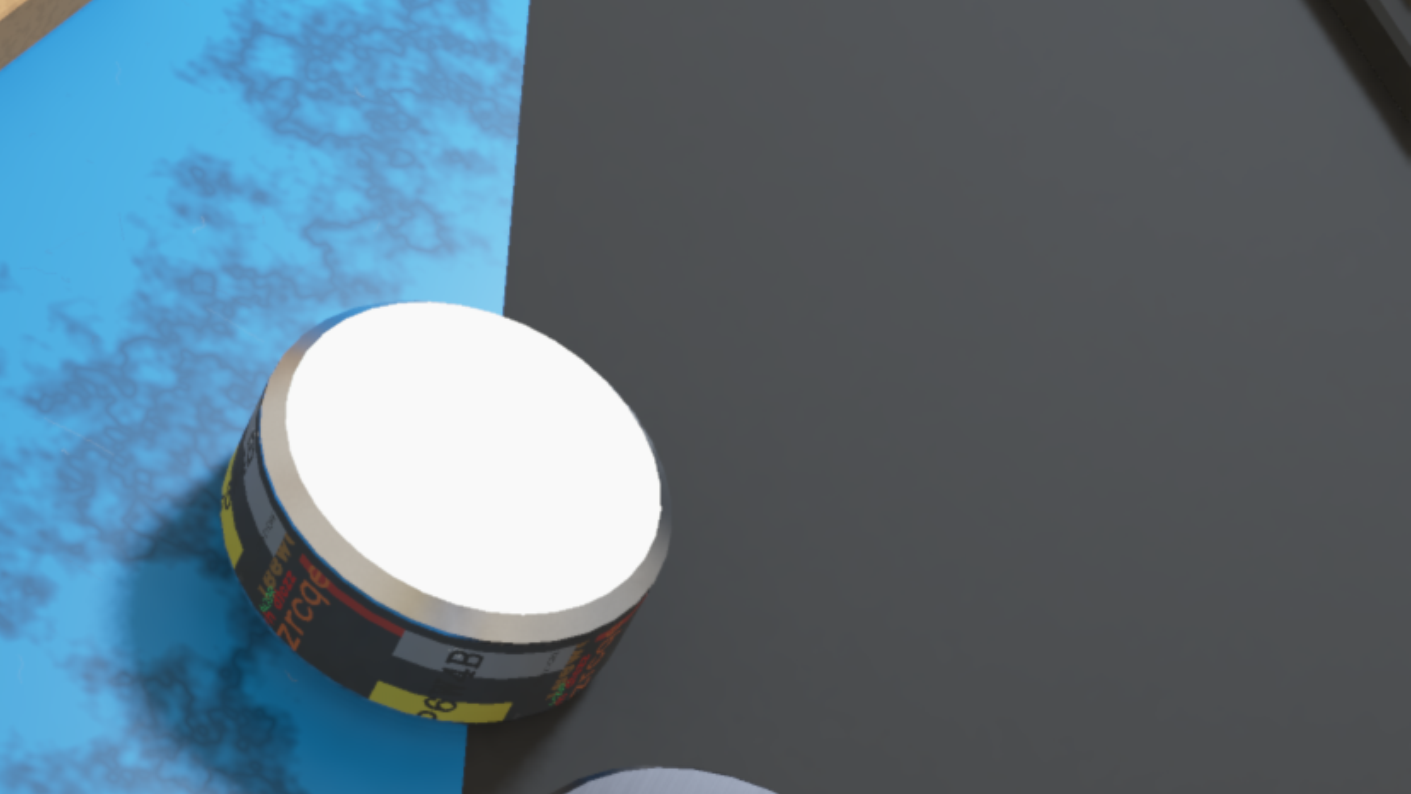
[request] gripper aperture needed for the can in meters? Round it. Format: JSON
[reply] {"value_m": 0.08}
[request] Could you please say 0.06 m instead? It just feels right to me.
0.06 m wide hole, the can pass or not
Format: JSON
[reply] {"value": false}
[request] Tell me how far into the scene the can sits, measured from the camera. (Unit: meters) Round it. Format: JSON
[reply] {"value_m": 0.95}
